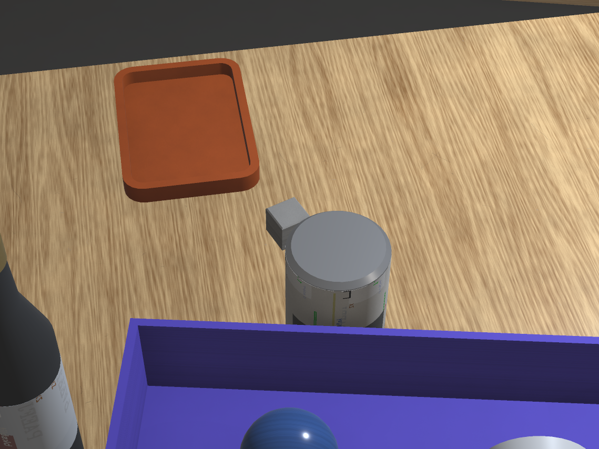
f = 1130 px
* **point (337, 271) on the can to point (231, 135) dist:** 11.3 inches
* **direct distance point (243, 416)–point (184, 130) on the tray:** 12.2 inches
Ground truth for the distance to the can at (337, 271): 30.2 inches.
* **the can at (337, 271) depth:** 30.2 inches
